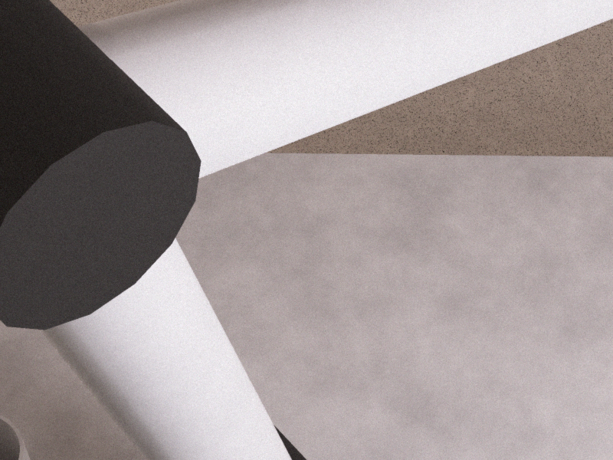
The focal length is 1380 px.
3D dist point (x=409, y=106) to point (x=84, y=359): 62.9 in
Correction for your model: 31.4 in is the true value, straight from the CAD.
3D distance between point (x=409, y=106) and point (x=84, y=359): 31.4 in
